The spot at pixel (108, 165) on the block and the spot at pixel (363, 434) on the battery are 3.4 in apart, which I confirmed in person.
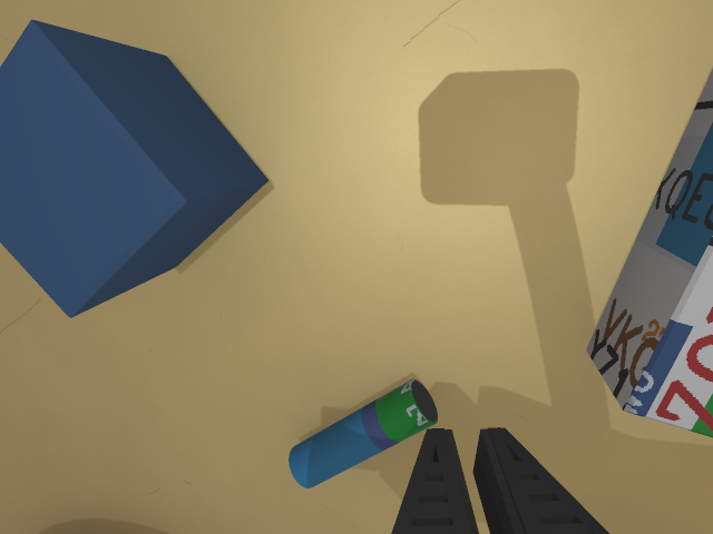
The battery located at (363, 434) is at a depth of 4.6 in.
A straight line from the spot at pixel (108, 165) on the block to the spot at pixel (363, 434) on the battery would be 3.4 in long.
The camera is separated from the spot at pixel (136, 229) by 3.2 in.
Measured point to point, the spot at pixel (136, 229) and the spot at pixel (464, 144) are 2.8 in apart.
